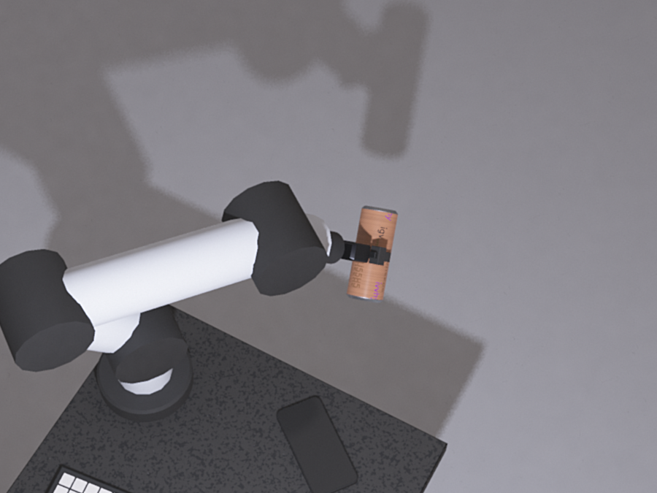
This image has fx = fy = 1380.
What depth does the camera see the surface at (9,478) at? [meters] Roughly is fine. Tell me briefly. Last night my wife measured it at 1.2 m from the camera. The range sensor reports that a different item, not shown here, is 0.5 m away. From what you told me, 1.2 m.
